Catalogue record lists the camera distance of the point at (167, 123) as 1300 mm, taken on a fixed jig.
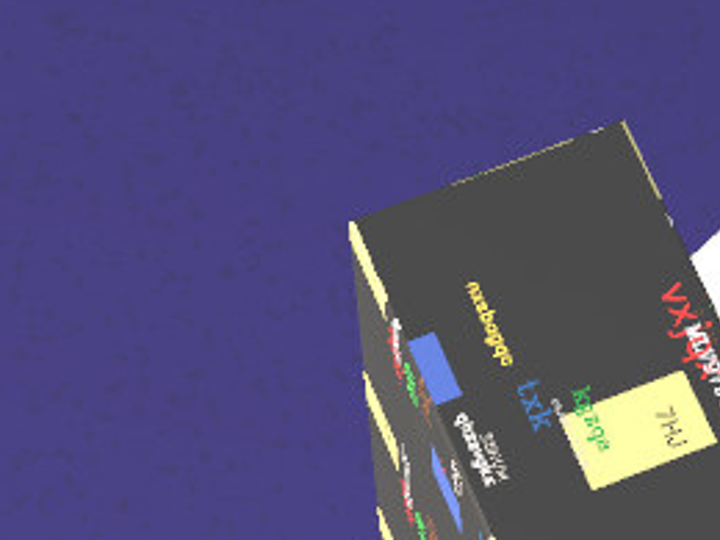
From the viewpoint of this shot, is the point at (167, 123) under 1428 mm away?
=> yep
